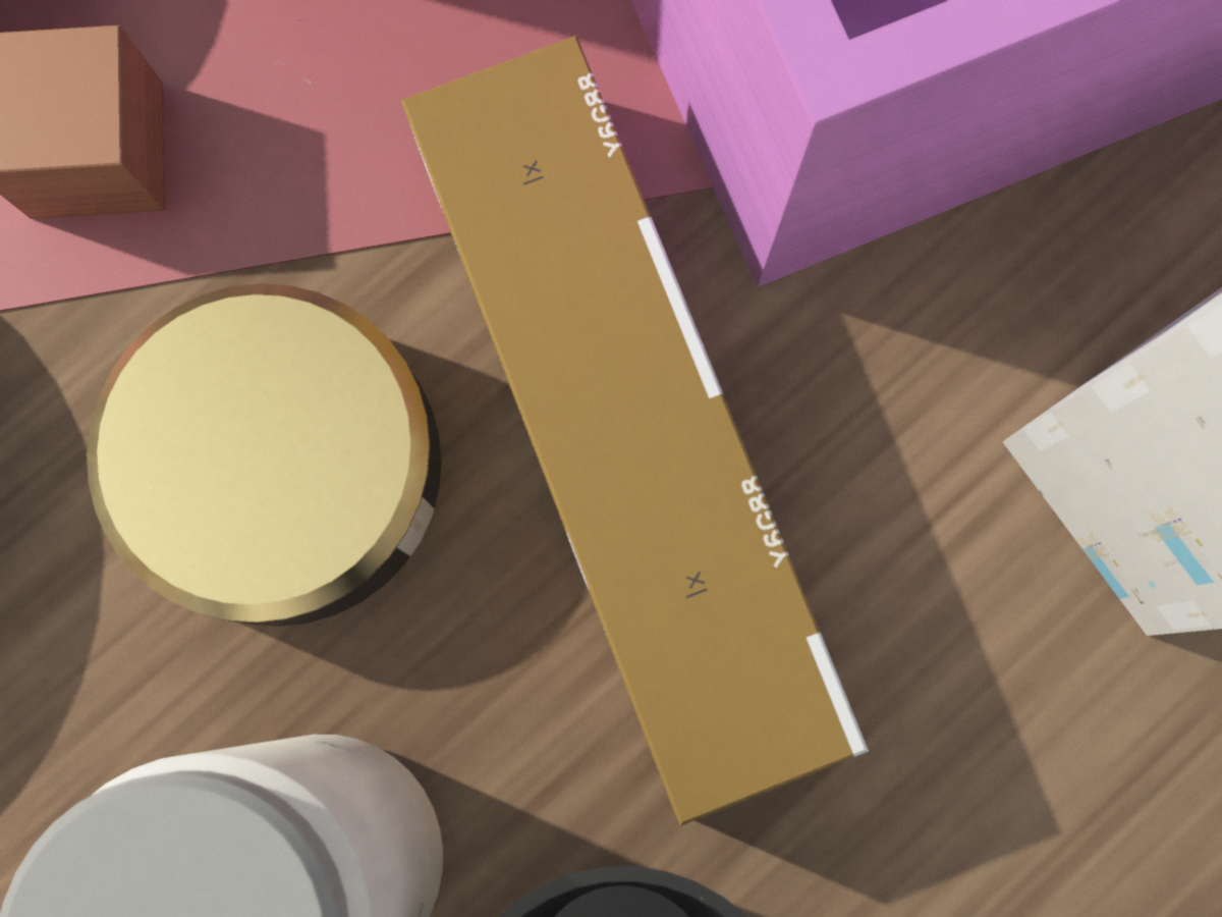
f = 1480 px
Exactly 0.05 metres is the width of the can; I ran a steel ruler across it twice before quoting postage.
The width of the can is 0.05 metres.
